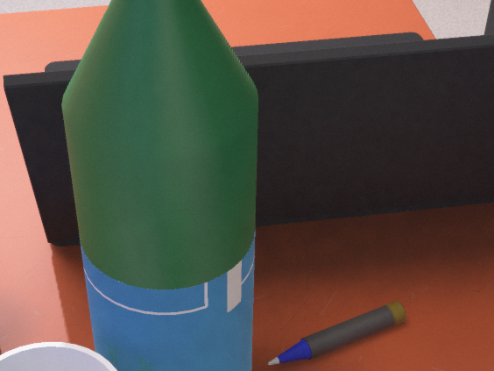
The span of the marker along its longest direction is 99 millimetres.
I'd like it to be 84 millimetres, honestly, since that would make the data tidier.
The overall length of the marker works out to 99 millimetres.
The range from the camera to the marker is 613 millimetres.
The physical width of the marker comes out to 14 millimetres.
